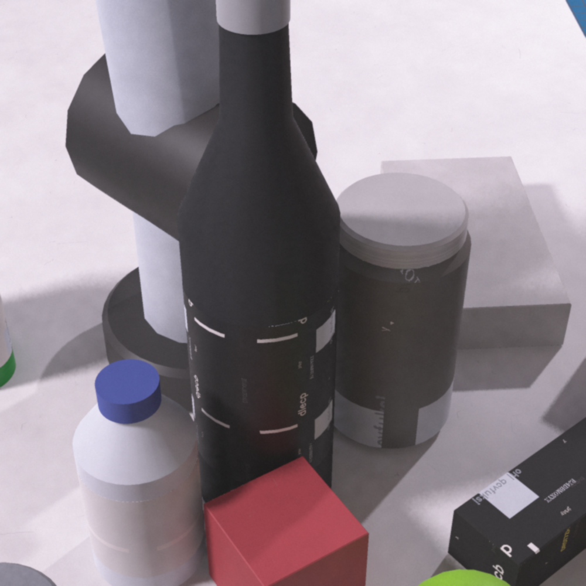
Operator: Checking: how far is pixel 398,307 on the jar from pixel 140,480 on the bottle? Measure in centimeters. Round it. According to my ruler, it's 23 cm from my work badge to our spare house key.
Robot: 16
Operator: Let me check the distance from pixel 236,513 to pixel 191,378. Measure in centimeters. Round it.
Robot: 7
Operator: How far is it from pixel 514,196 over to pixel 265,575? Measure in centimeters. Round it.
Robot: 38
